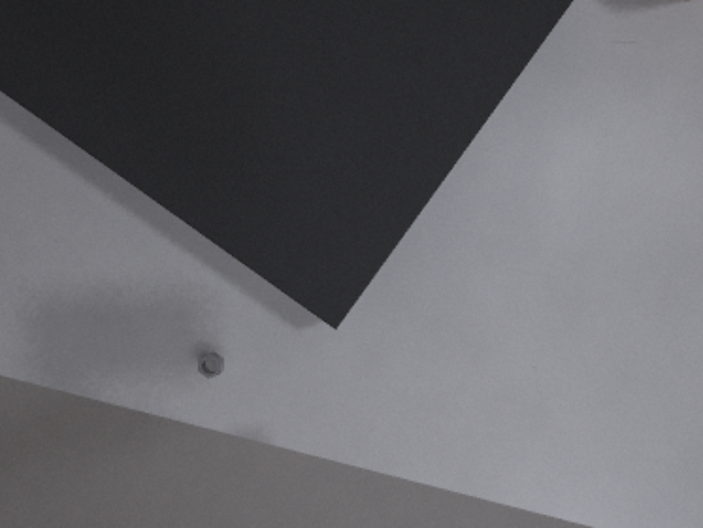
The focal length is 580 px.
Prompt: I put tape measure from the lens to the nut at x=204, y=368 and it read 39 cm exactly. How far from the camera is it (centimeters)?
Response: 39

